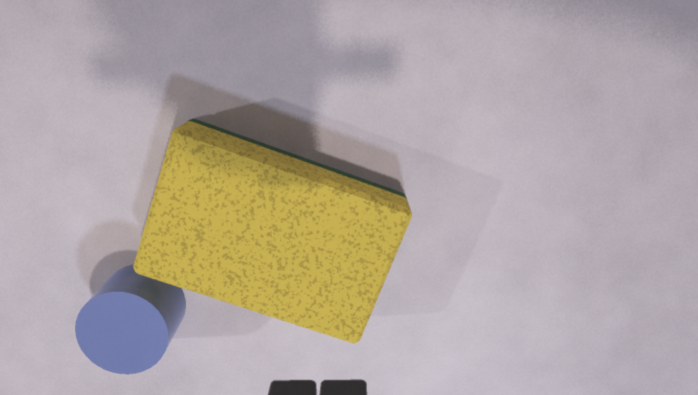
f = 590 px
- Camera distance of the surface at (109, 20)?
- That's 24.1 centimeters.
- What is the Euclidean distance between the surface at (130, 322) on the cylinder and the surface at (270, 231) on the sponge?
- ~7.1 centimeters
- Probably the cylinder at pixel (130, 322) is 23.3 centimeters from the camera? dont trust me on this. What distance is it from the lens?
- It's 24.7 centimeters away.
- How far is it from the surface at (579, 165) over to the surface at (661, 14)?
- approx 6.9 centimeters
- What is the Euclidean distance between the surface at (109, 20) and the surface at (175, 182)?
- Straight line: 7.2 centimeters.
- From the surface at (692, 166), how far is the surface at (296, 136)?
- ~17.4 centimeters
